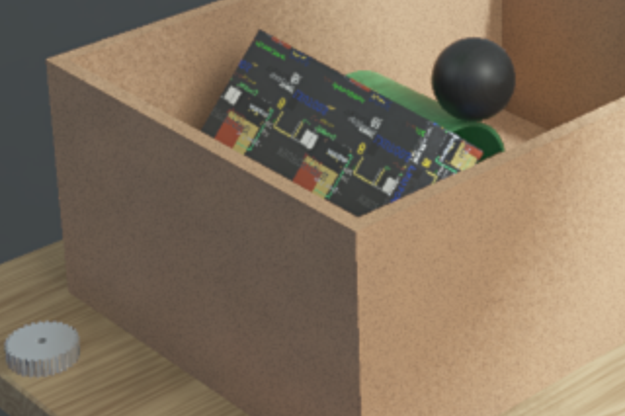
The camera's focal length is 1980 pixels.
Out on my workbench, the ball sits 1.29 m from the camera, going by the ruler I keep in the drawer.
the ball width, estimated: 0.05 m
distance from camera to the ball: 1.29 m
